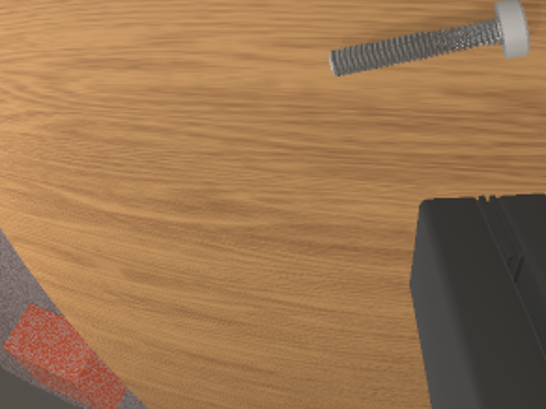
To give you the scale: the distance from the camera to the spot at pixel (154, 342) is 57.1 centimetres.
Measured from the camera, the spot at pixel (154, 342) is 57.1 centimetres away.
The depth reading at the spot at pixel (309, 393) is 55.1 centimetres.
